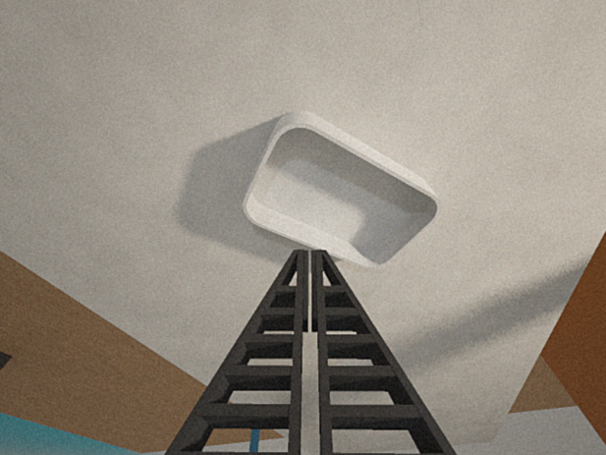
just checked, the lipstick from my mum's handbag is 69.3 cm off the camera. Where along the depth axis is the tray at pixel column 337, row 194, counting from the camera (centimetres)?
20.9 centimeters.
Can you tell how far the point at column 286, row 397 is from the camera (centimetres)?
51.3 centimeters.
